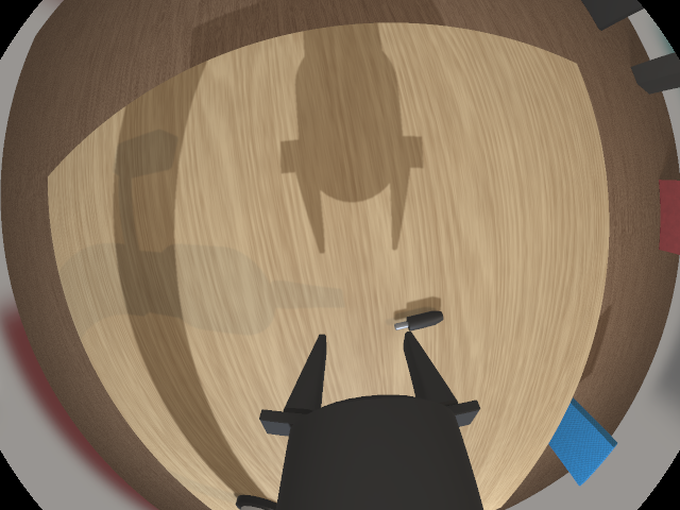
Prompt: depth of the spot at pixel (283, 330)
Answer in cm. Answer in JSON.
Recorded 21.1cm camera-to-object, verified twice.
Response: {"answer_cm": 21.1}

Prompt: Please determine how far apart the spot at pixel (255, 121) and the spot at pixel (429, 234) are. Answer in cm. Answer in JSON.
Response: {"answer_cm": 17.6}

